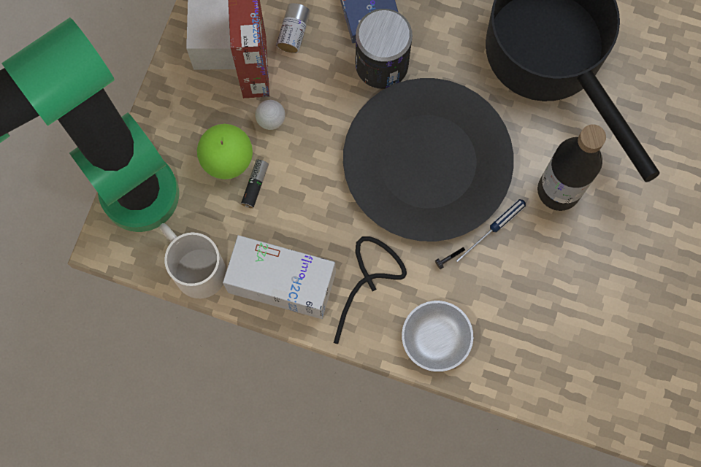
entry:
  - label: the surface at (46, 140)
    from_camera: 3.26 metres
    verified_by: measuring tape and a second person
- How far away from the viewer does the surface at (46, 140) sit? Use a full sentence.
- In camera coordinates, the surface at (46, 140) has a depth of 3.26 metres.
